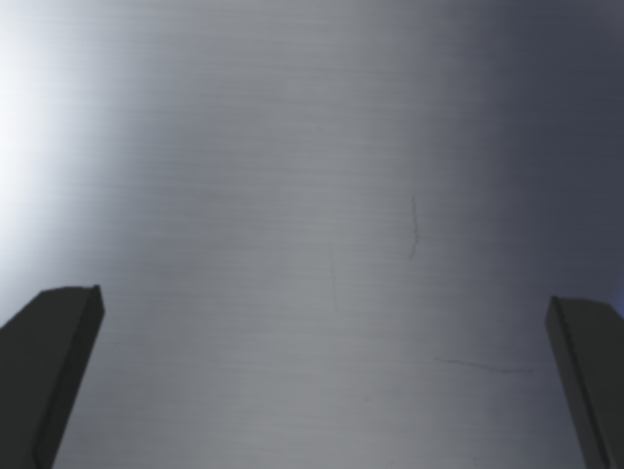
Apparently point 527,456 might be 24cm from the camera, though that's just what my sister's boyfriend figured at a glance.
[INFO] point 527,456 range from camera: 32.7cm
